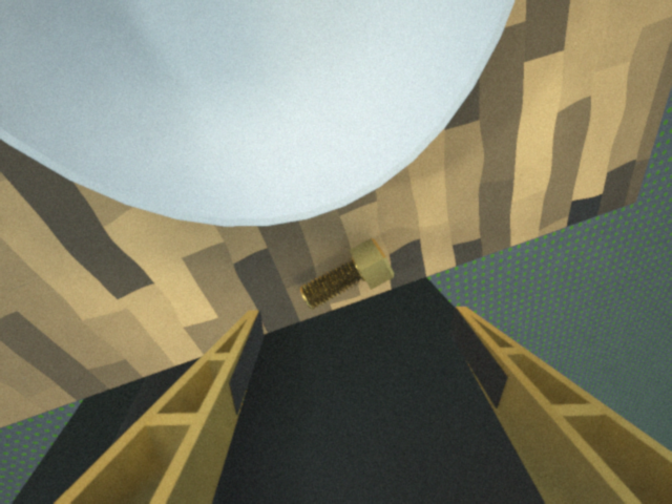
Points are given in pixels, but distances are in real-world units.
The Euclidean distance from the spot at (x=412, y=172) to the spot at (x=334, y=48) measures 6.9 cm.
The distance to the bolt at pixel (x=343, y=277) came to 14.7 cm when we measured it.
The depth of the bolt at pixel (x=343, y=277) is 14.7 cm.
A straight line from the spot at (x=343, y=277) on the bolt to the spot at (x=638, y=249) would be 198.1 cm long.
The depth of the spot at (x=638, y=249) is 136.4 cm.
